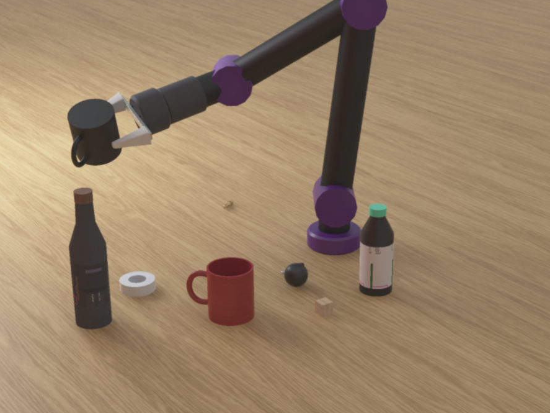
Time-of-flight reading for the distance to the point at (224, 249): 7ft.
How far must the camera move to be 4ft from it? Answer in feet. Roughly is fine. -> It works out to 3ft.
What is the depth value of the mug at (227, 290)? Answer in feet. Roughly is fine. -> Measured from the camera, the mug at (227, 290) is 6ft away.
